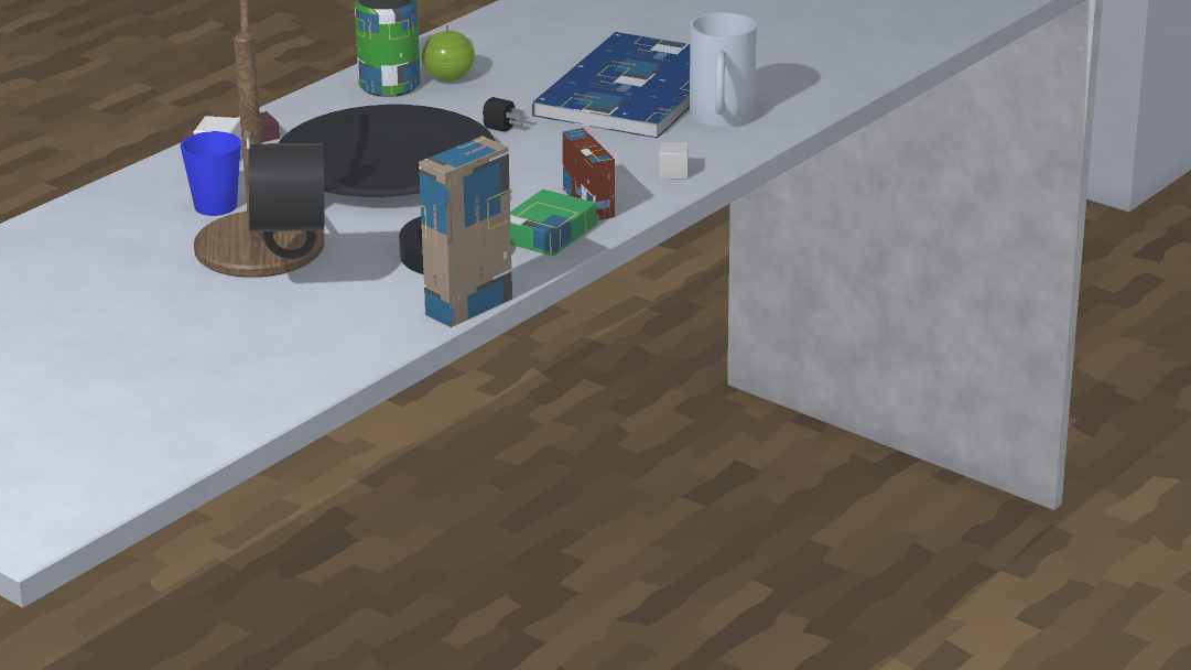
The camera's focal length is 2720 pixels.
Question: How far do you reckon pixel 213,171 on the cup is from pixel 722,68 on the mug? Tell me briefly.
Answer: Between pixel 213,171 on the cup and pixel 722,68 on the mug, the distance is 2 feet.

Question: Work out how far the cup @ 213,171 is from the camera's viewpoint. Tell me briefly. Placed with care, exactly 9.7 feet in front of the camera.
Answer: The depth of the cup @ 213,171 is 9.7 feet.

